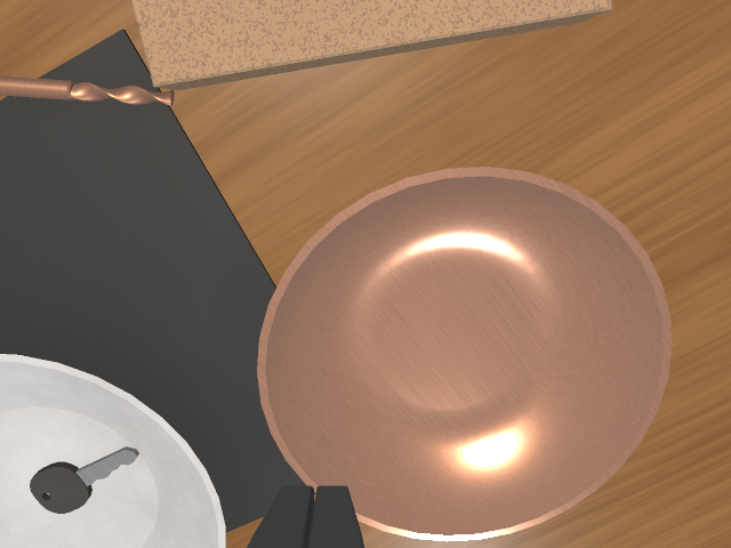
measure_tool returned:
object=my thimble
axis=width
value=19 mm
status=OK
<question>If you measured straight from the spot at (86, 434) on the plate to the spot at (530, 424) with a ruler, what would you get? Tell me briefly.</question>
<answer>Somewhere around 190 mm.</answer>
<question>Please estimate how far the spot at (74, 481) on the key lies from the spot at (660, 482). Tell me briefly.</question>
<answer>Estimated: 266 mm.</answer>
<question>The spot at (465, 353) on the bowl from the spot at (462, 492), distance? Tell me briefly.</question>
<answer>About 59 mm apart.</answer>
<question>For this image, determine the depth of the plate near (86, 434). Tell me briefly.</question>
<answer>219 mm from the camera.</answer>
